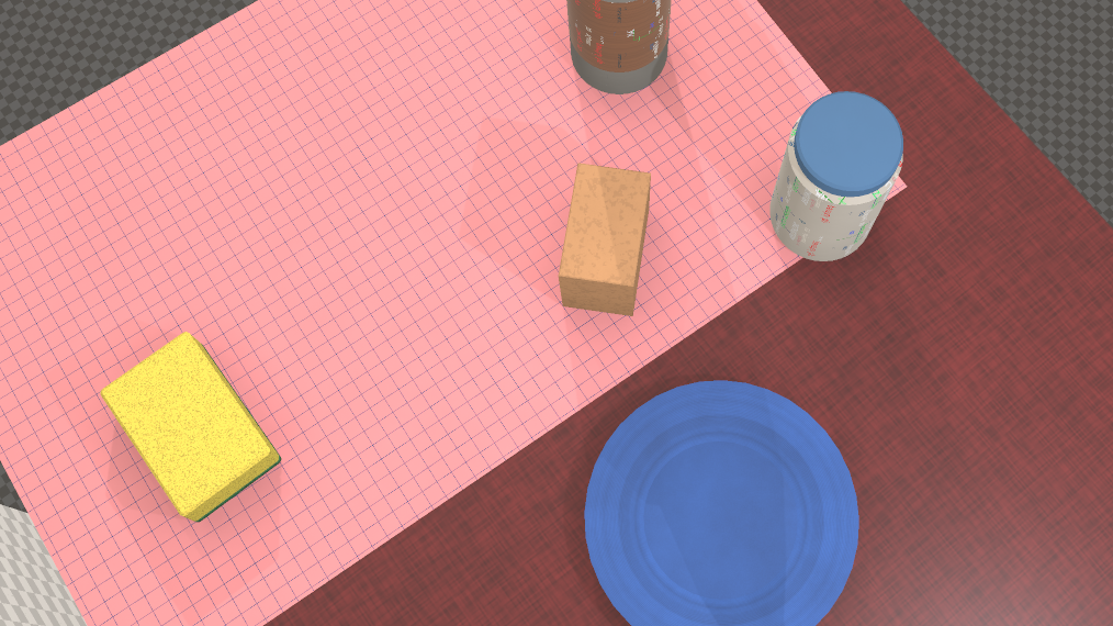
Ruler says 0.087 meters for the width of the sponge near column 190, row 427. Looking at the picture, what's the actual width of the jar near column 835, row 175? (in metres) 0.087 meters
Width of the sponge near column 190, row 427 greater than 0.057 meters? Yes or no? yes
